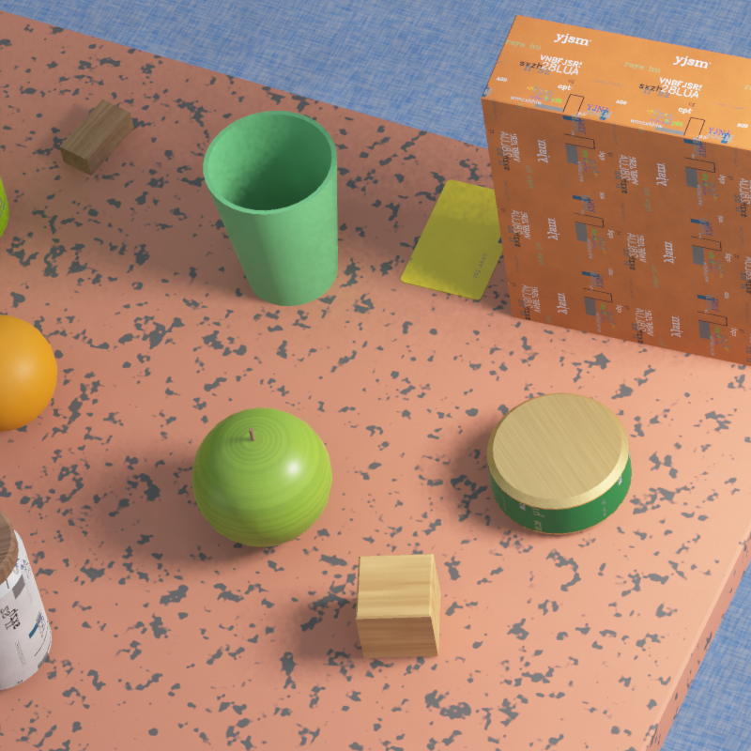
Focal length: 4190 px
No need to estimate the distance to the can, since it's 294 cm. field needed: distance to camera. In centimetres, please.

294 cm

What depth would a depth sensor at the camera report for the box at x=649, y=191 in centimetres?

approximately 290 cm

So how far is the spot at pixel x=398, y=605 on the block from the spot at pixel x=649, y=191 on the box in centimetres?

approximately 33 cm

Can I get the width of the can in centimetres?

approximately 10 cm

